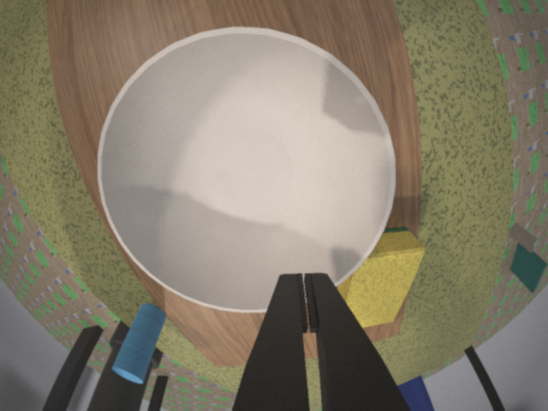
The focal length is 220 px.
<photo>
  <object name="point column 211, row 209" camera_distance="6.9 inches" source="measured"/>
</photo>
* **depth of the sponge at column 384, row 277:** 6.6 inches
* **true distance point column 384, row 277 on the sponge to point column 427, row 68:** 7.2 inches
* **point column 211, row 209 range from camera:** 6.9 inches
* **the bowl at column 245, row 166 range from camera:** 6.4 inches
